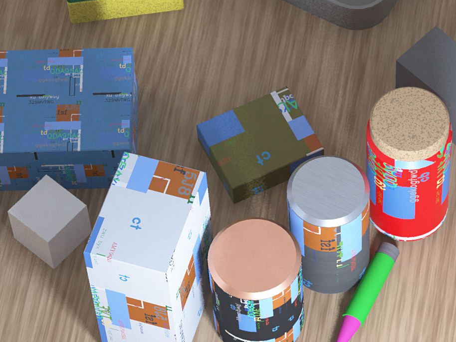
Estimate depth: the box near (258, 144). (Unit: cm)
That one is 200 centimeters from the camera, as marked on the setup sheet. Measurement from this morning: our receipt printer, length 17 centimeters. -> 200
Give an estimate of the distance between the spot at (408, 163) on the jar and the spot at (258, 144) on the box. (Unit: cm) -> 18
